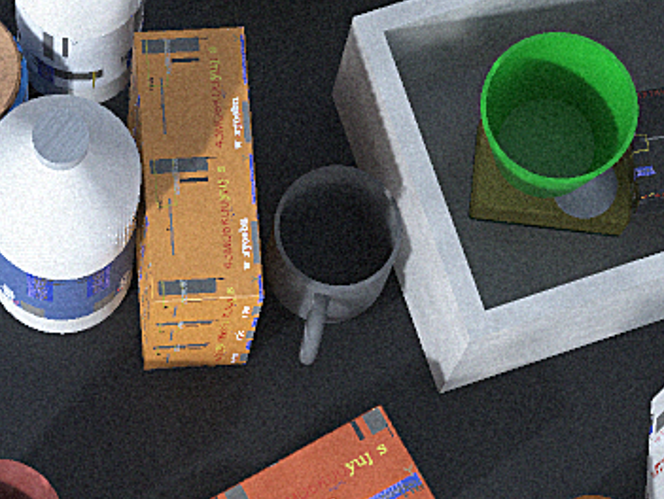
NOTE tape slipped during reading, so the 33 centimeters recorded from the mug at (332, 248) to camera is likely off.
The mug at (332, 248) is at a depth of 215 centimeters.
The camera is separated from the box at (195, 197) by 194 centimeters.
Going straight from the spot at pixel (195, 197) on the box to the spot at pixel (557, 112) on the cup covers 26 centimeters.
